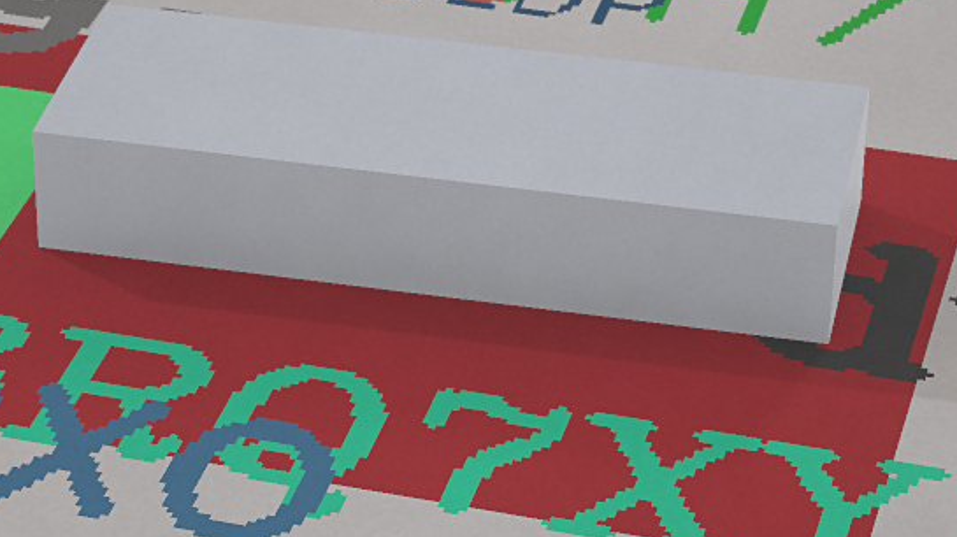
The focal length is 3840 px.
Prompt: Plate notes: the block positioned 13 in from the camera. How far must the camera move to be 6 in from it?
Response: Going by the figure you gave, it's 7 in.

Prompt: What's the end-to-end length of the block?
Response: 3 in.

